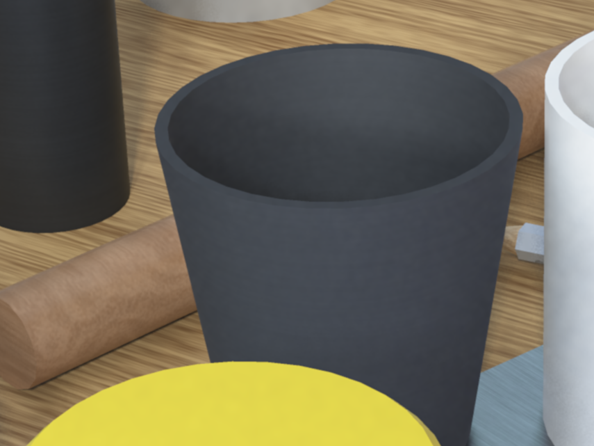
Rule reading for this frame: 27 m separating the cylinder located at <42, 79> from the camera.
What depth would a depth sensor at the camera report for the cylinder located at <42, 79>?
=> 27 m can't be right. It looks like about 27.1 inches.
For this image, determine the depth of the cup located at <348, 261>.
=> about 21.6 inches
